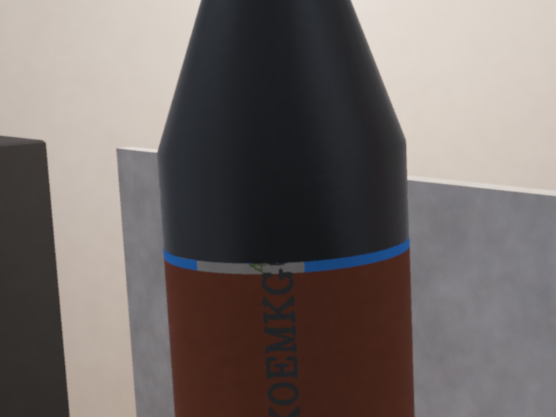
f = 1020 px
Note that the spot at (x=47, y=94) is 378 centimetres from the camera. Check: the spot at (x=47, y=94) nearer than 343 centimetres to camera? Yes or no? No.
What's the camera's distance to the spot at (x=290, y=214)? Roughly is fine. About 27 centimetres.
